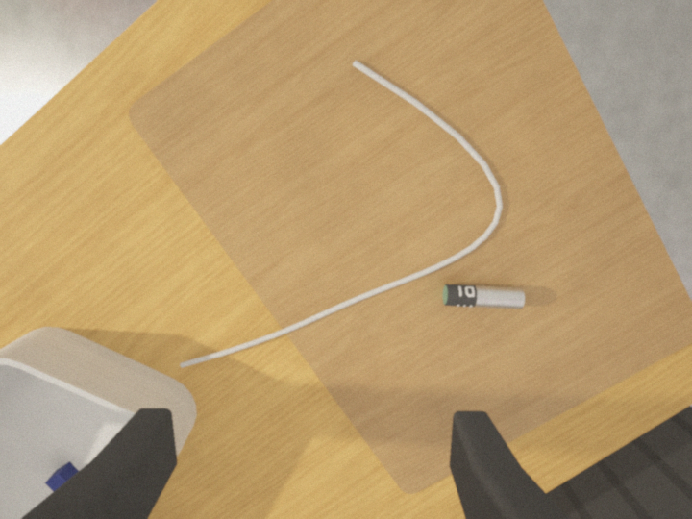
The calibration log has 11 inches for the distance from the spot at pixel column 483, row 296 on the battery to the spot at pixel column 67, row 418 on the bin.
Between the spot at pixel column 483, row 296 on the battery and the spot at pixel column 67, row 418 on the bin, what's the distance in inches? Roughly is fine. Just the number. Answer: 11
